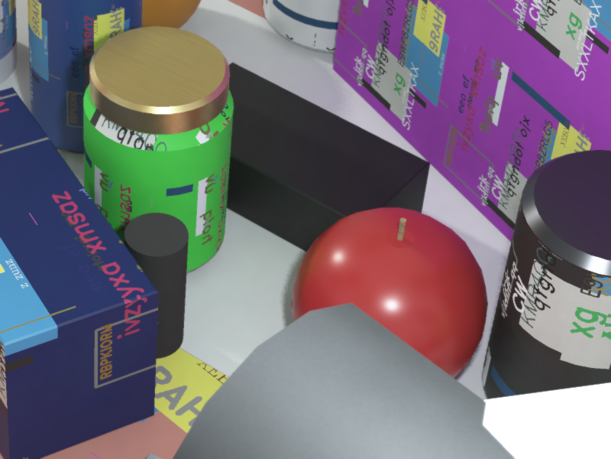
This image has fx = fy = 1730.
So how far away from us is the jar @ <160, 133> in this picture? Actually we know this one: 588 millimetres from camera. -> That's given as 588 millimetres.
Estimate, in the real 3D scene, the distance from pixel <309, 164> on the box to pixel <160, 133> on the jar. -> I get 81 millimetres.
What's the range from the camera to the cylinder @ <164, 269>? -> That's 580 millimetres.
